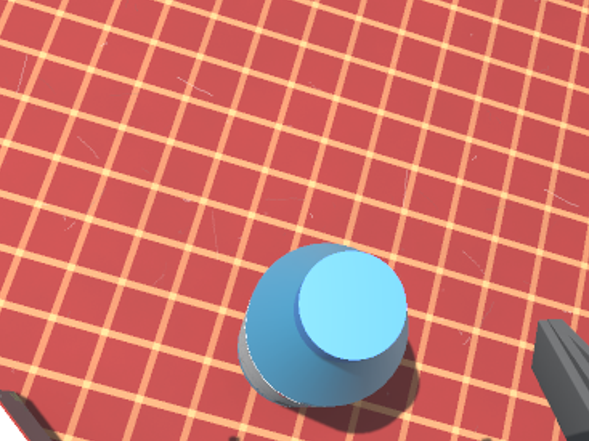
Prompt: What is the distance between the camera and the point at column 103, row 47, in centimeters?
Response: about 35.9cm

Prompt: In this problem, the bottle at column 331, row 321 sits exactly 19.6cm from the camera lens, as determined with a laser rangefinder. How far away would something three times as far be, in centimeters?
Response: 58.8cm

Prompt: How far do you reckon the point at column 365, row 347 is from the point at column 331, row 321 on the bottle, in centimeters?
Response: about 1.1cm

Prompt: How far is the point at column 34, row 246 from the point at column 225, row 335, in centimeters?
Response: about 9.5cm

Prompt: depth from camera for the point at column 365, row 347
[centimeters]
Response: about 19.5cm

